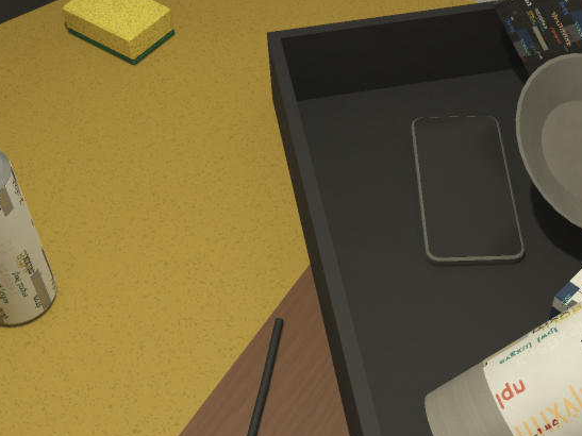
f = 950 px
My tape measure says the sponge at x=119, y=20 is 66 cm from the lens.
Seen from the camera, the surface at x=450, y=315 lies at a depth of 52 cm.
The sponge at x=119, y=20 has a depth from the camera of 66 cm.
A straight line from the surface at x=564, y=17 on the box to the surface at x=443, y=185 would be 12 cm long.
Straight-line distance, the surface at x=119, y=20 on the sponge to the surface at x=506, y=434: 41 cm.
